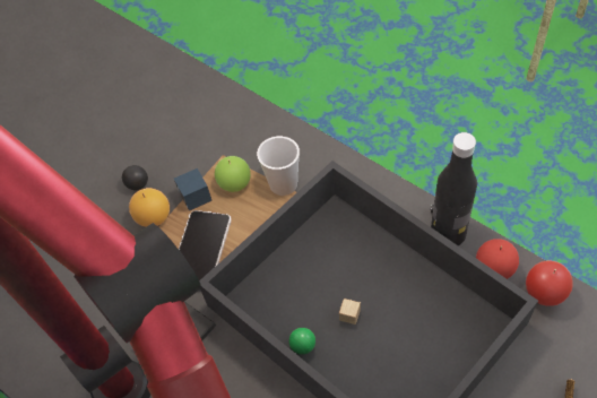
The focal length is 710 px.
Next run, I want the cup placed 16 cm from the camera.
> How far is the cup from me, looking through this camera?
Around 120.9 cm.
